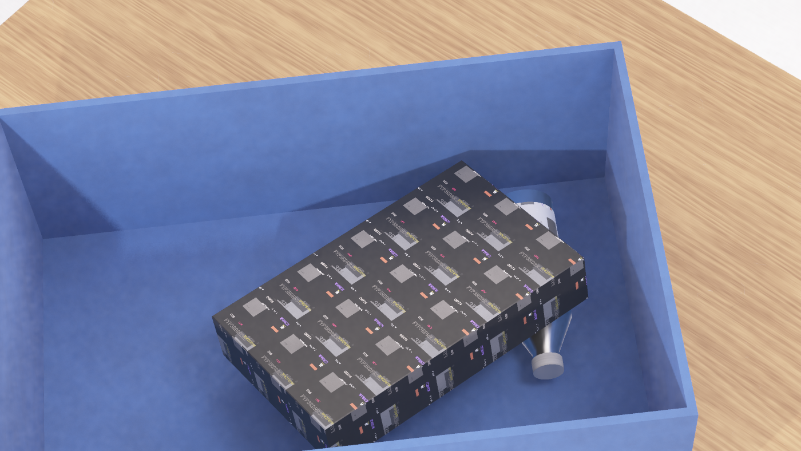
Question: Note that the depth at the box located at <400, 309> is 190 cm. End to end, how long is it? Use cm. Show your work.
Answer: Depth ≈ 190.0 cm (as stated)
Edge pixels: (264, 396), (541, 224)
Size in pixels = √((541 - 264)² + (396 - 224)²) = 326 px
Focal length ≈ 2000 px
Actual size = depth × size in pixels / focal length = 190.0 × 326 / 2000 = 31.0 cm
